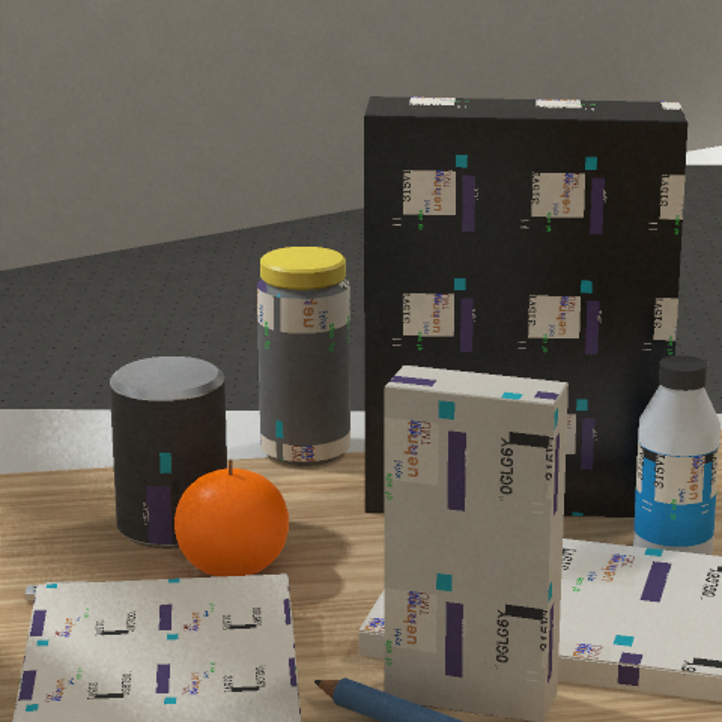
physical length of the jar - 16 cm
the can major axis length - 13 cm
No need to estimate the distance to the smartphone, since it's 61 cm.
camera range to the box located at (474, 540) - 104 cm
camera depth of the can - 124 cm
